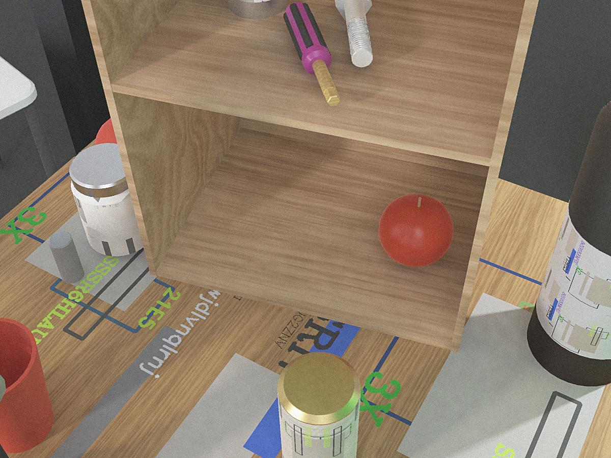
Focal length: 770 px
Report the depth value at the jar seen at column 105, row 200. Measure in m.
Around 0.685 meters.
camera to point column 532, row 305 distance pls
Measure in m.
Around 0.695 meters.
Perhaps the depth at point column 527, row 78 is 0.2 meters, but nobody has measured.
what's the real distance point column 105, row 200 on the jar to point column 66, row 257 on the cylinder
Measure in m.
Around 0.063 meters.
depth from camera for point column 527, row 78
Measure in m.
Around 2.382 meters.
